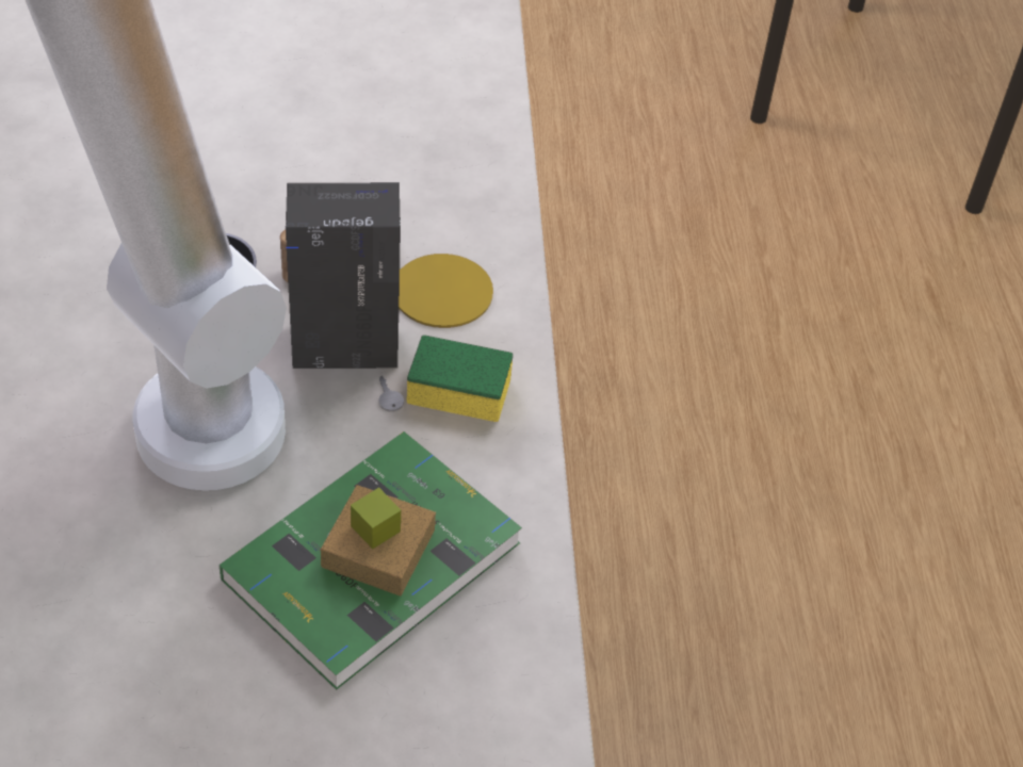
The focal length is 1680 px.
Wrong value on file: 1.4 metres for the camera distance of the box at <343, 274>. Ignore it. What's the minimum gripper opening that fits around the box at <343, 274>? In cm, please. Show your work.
Distance ≈ 149.2 cm
Edge pixels: (288, 275), (399, 275)
Span in the image = 399 − 288 = 111 px
Actual span = distance × span in the image ÷ focal length = 149.2 × 111 ÷ 1680 = 9.9 cm
